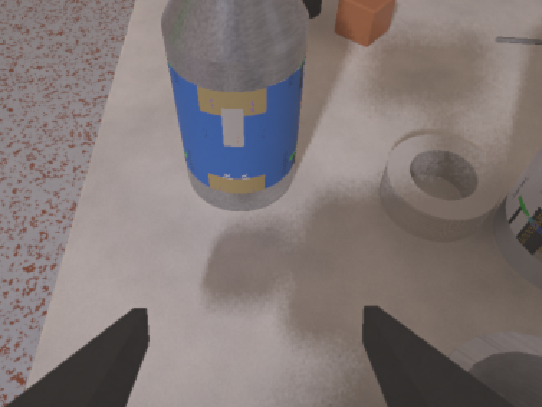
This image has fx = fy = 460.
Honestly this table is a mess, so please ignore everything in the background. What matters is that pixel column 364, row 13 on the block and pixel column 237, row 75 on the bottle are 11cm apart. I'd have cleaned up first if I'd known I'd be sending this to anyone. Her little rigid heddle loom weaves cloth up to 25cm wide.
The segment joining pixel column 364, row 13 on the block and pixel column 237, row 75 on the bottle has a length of 11cm.
